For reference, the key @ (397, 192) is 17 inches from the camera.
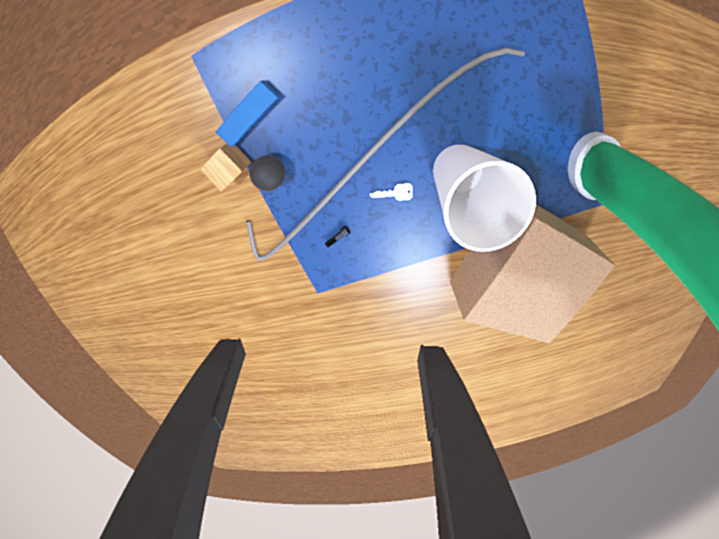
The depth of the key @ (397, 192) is 17 inches.
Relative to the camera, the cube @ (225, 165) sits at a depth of 14.4 inches.
